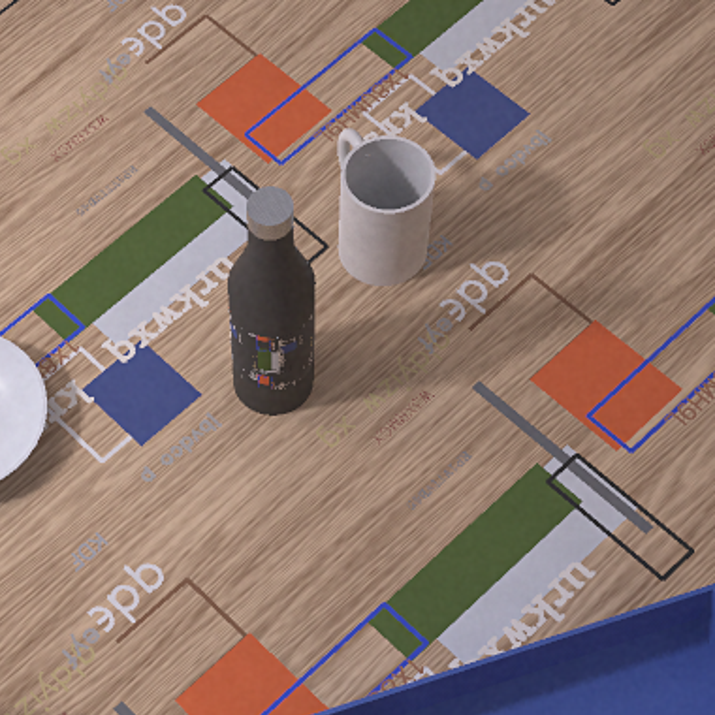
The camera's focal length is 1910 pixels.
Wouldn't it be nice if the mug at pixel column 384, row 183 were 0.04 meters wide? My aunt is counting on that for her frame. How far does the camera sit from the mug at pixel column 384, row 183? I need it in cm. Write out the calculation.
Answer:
Real size ≈ 6.6 cm
Opposite edges: (339, 206), (431, 206)
Size in pixels = 431 - 339 = 92 px
Depth = focal length · real size / size in pixels = 1910 · 6.6 / 92 = 137.0 cm
